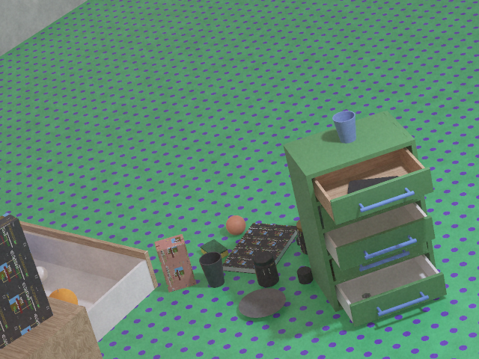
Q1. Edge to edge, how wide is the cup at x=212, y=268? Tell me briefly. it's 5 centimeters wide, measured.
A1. 5 centimeters

